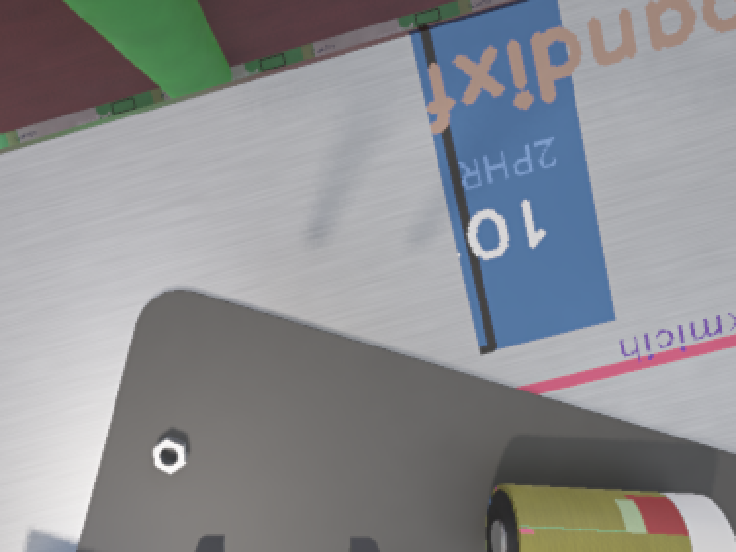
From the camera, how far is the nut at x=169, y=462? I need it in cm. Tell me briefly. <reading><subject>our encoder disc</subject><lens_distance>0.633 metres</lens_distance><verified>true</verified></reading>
The nut at x=169, y=462 sits about 20.3 centimetres away.
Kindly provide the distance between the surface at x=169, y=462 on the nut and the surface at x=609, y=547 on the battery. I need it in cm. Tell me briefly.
Around 13.4 centimetres, point to point.
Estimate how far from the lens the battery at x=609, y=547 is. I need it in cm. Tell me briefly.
That's 18.9 centimetres.
